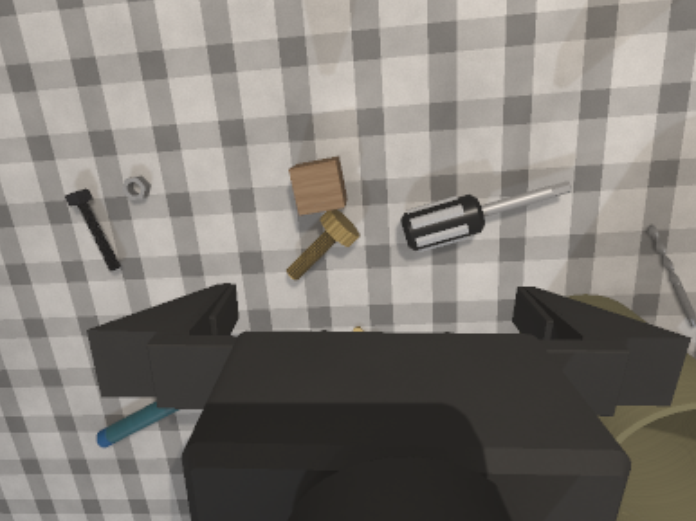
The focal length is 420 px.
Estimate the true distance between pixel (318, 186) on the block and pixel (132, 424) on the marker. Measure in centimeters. 21.7cm
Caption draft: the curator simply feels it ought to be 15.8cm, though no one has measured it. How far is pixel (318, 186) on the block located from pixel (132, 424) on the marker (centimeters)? 21.7cm
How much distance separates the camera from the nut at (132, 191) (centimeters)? 24.6cm
